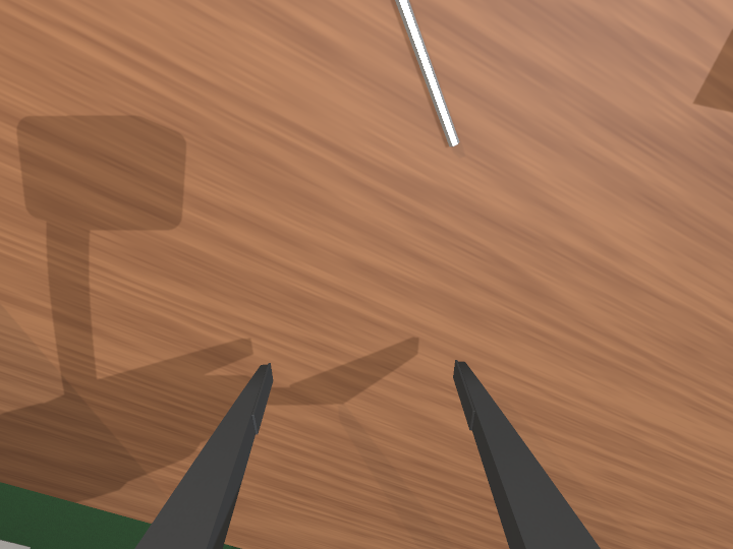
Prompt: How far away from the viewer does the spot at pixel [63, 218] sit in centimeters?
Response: 15.9

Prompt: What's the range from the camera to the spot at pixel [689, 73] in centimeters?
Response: 13.3

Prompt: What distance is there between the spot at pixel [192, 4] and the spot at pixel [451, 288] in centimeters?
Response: 14.2

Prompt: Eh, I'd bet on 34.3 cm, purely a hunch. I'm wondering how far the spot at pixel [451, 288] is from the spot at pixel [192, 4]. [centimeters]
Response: 14.2

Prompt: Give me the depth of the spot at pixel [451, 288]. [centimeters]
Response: 17.2

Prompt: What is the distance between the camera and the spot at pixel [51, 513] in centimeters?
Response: 181.1

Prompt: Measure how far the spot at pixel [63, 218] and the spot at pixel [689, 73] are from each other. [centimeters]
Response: 24.4

